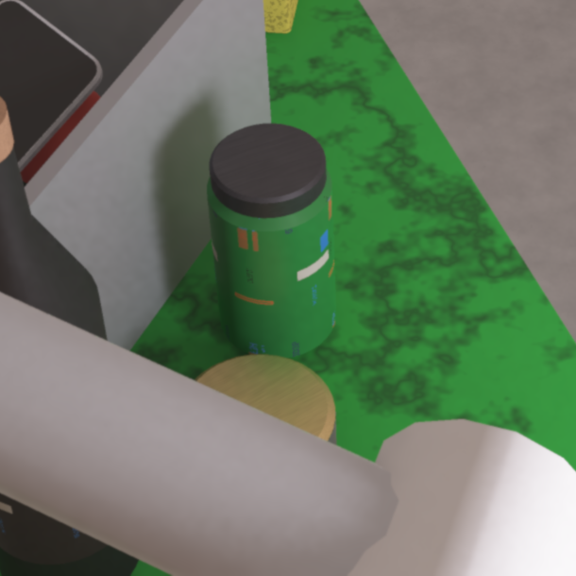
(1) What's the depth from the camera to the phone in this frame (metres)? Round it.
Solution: 0.93
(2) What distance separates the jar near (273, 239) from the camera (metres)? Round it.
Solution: 0.92
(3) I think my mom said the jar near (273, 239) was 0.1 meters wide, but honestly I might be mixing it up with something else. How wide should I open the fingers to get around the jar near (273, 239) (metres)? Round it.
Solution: 0.07
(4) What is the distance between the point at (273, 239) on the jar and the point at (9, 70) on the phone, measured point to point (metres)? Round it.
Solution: 0.17
